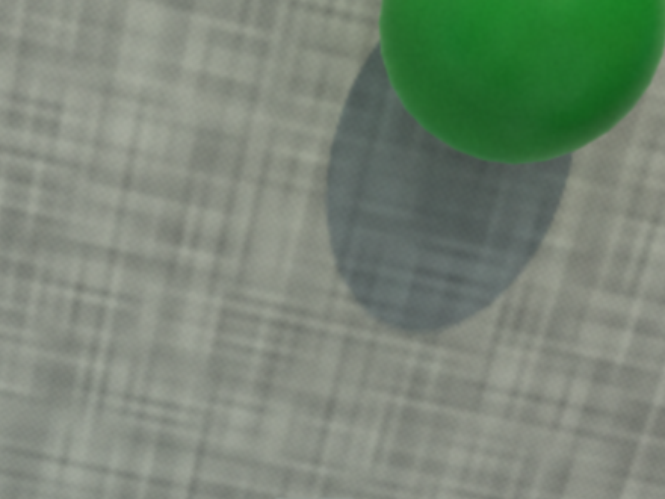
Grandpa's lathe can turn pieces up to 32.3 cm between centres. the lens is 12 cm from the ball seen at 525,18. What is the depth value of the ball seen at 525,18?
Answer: 12 cm.
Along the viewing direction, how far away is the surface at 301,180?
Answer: Approximately 16.8 cm.
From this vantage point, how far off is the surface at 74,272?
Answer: Approximately 17 cm.
